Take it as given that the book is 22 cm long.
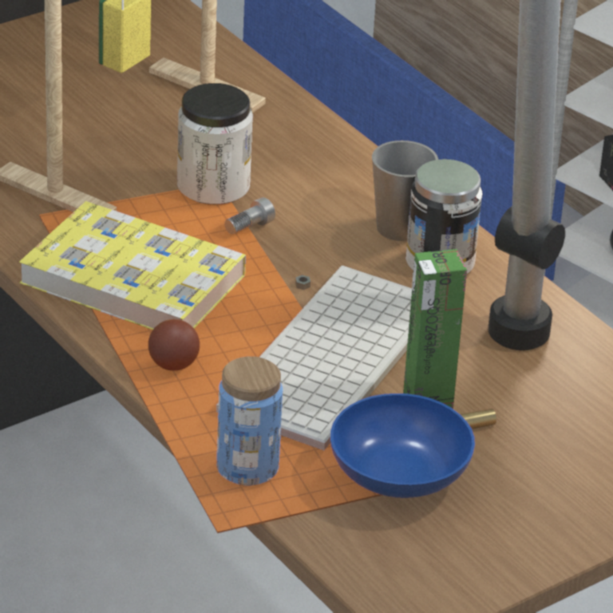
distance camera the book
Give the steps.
True span = 22.0 cm, as given
Endpoints: (43, 239), (221, 299)
Span in the image = sqrt((221 - 43)**2 + (299 - 239)**2) = 188 px
Focal length ~ 2630 px
Depth = focal length * true span / span in the image = 2630 * 22.0 / 188 = 307.8 cm
